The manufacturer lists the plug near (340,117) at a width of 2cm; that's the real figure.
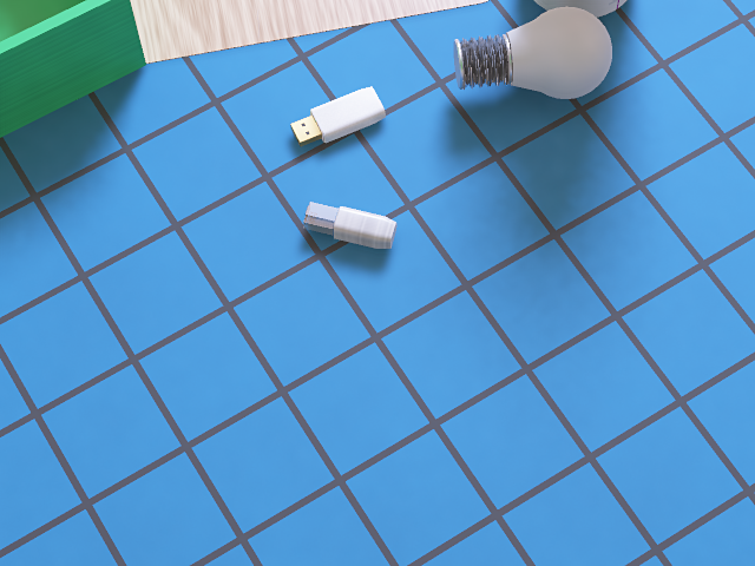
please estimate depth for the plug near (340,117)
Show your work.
Real span ~ 2.0 cm (your figure)
Opposite edges: (330, 102), (344, 135)
Span in the image = sqrt((344 - 330)**2 + (135 - 102)**2) = 36 px
Focal length ~ 1630 px
Depth = focal length * real span / span in the image = 1630 * 2.0 / 36 = 90.6 cm
